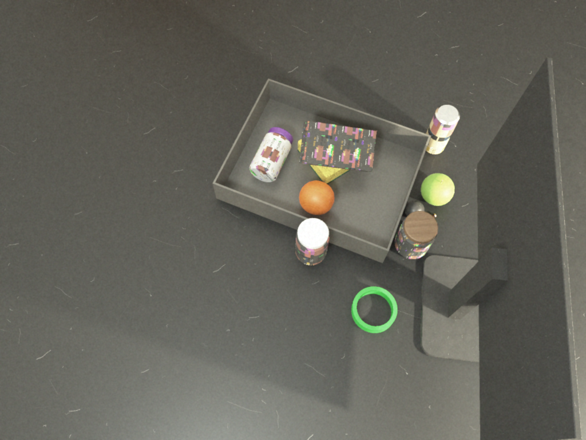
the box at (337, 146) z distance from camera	1.22 meters.
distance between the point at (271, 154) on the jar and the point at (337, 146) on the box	0.15 meters.
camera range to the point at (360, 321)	1.14 meters.
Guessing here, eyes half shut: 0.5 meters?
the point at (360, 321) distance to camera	1.14 meters.
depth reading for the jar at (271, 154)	1.24 meters.
